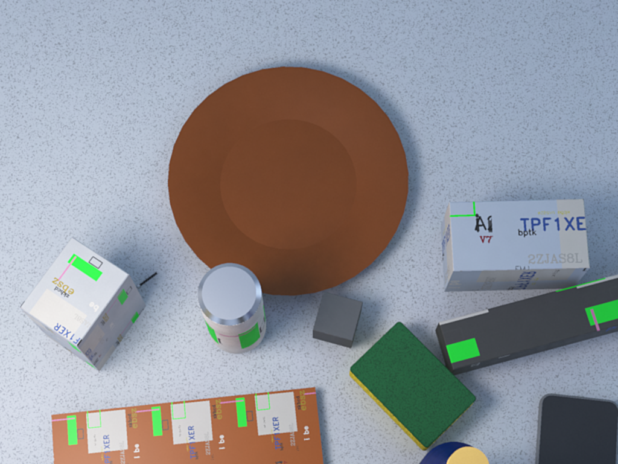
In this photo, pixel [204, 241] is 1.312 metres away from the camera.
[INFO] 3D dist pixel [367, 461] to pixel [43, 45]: 0.549 metres
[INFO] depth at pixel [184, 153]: 1.337 metres
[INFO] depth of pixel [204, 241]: 1.312 metres
